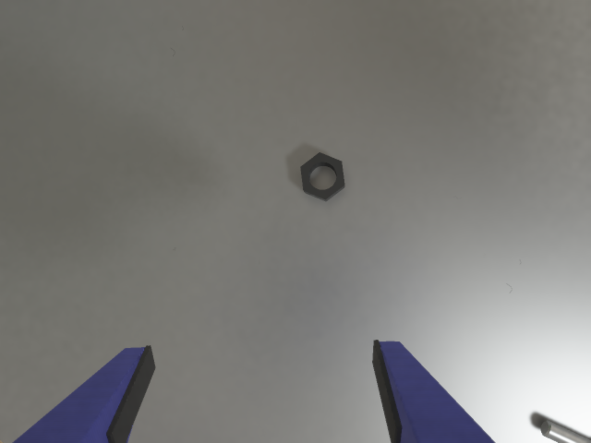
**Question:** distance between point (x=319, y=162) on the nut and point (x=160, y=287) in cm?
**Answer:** 10

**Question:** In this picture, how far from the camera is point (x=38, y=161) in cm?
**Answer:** 22

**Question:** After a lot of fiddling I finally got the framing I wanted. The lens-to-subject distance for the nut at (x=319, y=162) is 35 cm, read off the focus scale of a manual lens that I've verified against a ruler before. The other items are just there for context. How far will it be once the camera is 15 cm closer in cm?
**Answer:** 20

